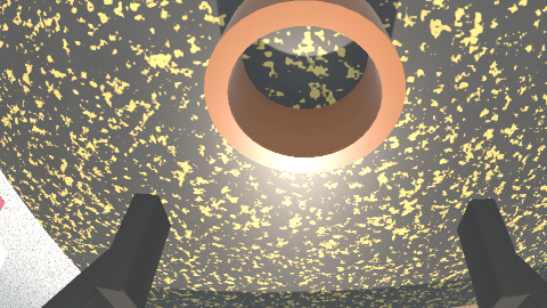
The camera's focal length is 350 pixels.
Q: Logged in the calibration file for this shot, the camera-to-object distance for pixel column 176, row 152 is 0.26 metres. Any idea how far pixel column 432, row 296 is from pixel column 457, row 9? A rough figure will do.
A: 0.36 metres
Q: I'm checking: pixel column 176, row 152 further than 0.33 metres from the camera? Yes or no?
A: no
